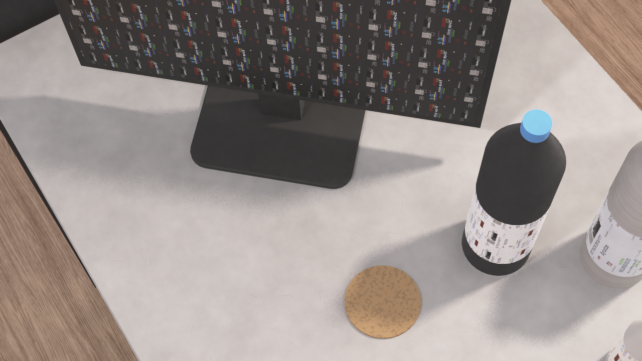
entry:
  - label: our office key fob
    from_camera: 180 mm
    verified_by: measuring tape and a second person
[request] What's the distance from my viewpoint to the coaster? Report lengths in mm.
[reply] 1282 mm
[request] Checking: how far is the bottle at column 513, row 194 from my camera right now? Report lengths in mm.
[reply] 1096 mm
